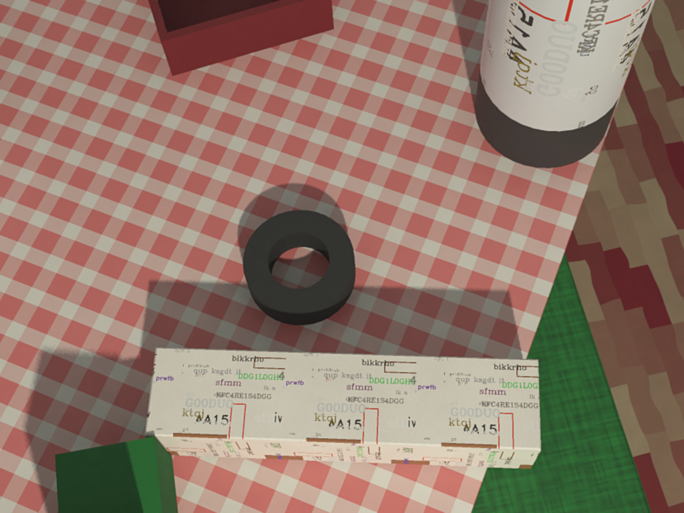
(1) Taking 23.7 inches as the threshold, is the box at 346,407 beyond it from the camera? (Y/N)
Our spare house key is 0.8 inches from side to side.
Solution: N
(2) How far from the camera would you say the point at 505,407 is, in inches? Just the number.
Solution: 18.9
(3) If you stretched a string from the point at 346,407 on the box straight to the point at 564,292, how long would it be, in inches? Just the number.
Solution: 5.5
